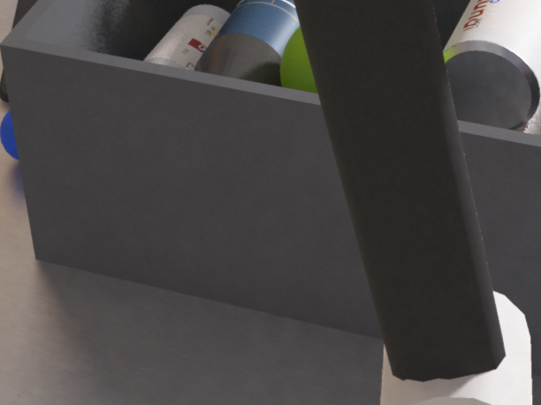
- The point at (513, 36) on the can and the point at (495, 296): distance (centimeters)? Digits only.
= 24.3
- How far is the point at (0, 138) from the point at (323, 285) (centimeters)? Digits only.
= 31
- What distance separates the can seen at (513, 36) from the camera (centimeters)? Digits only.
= 106.3
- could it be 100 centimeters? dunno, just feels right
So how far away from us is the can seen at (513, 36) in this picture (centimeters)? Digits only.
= 106.3
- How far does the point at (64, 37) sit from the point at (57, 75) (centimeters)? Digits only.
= 6.7
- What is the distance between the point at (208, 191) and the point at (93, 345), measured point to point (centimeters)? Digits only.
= 12.4
